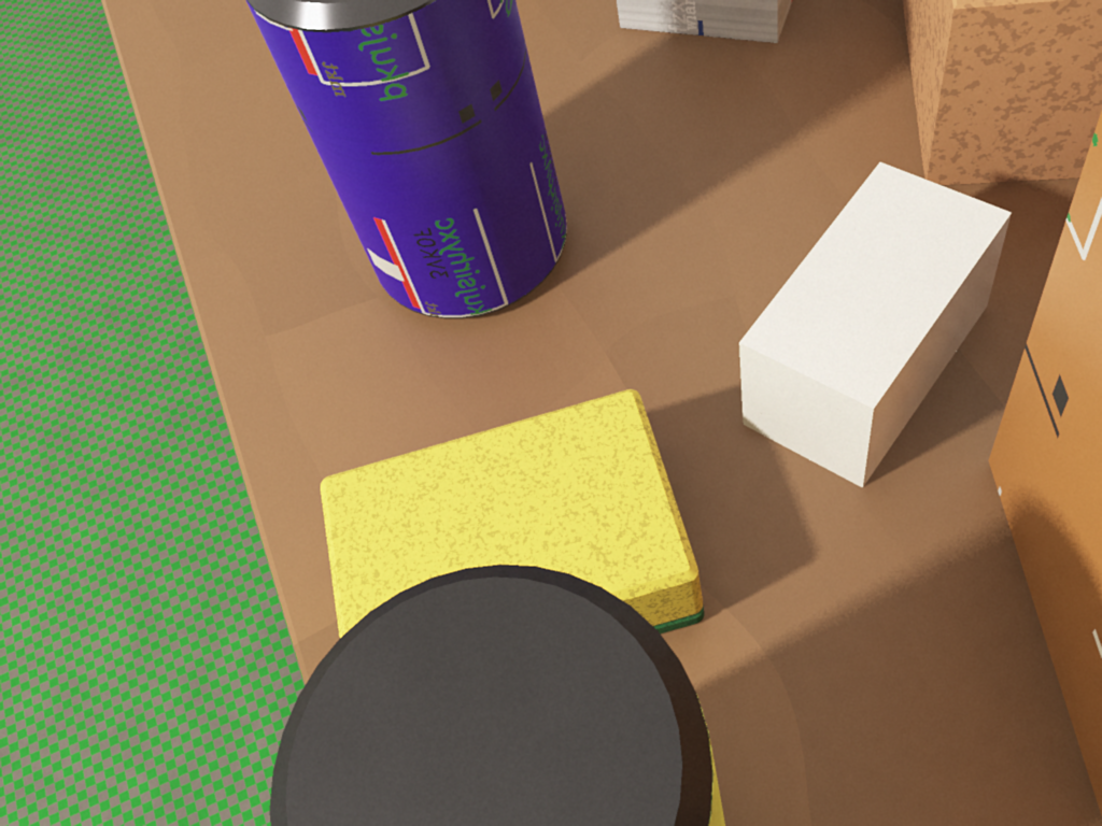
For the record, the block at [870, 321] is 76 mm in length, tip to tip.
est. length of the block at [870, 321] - 76 mm
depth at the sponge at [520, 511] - 264 mm
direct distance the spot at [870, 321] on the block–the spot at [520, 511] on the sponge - 94 mm
